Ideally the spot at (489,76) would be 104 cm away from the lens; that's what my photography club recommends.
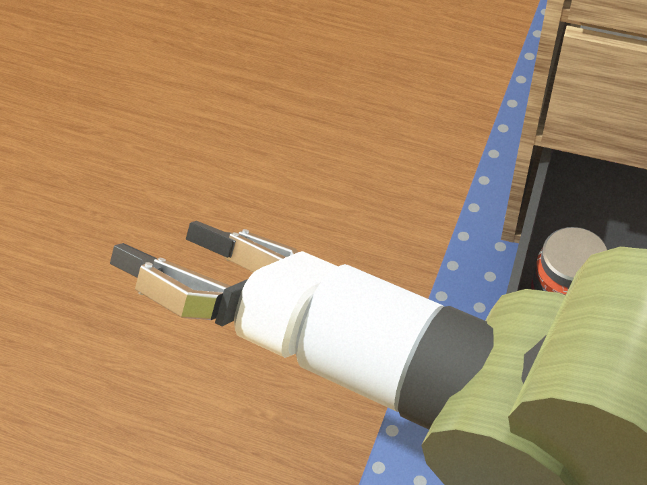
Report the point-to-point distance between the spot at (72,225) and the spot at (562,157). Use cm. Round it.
128 cm

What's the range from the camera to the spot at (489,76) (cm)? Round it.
243 cm

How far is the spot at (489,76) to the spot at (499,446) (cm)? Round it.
189 cm

